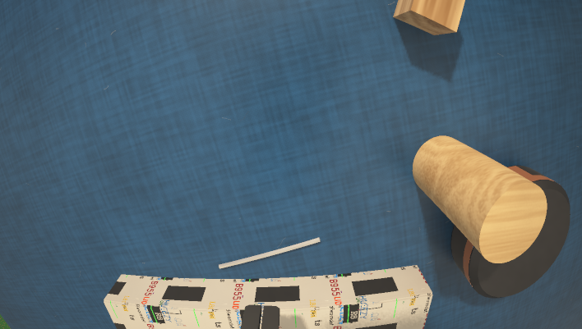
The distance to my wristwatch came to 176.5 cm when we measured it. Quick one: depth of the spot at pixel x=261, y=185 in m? Looks like 0.172 m.
